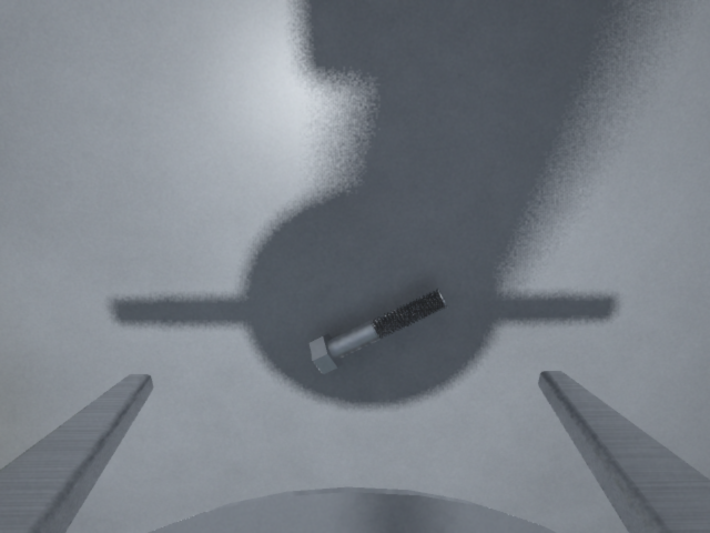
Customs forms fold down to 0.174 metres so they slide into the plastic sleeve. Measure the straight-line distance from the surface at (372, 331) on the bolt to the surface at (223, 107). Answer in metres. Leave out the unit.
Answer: 0.086
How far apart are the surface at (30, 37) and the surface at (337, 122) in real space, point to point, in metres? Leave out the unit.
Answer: 0.086
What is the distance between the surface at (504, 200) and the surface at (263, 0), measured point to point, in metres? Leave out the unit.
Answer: 0.092
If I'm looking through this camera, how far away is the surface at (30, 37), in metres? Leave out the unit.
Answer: 0.116
